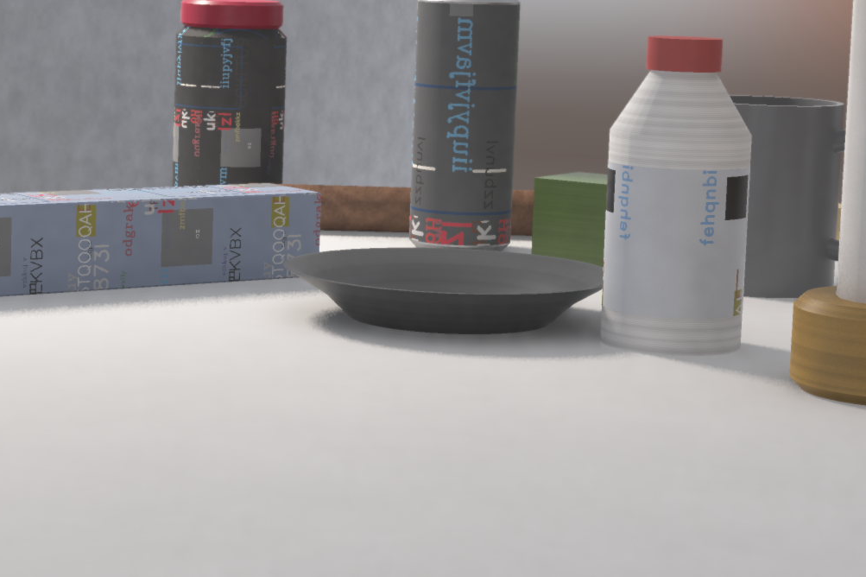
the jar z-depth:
136.5cm.
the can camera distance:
125.8cm.
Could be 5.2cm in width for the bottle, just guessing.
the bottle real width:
5.6cm.
